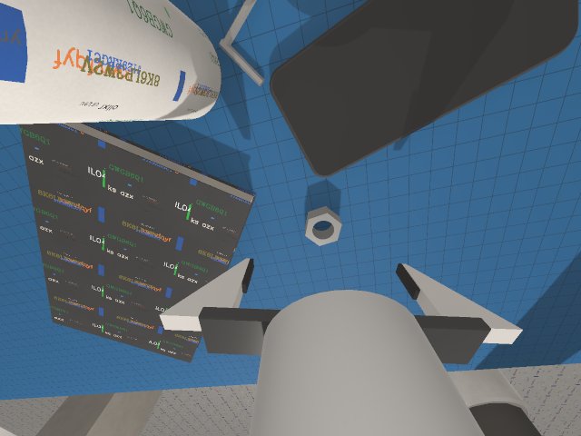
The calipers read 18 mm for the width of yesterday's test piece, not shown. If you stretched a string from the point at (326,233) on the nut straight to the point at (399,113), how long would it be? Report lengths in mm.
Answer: 95
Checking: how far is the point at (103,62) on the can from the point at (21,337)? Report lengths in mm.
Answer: 427
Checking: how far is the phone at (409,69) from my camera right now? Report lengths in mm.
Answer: 114
